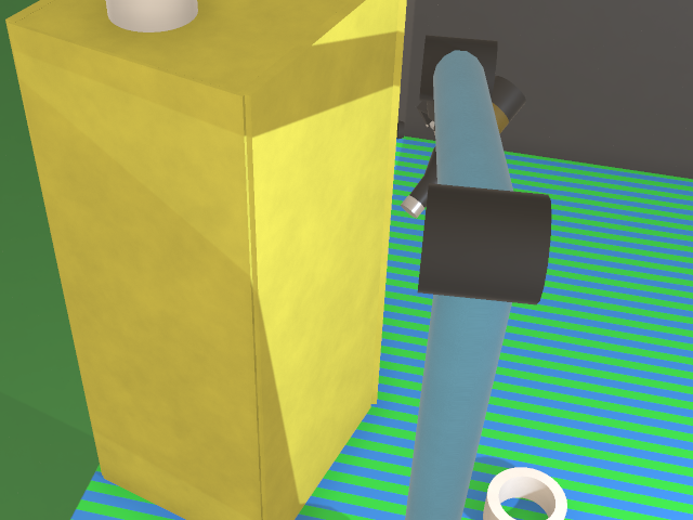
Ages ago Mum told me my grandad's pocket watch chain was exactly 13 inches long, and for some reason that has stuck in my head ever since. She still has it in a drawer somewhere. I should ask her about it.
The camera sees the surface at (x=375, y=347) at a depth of 56 inches.
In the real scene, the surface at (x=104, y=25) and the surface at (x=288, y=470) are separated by 24 inches, point to point.
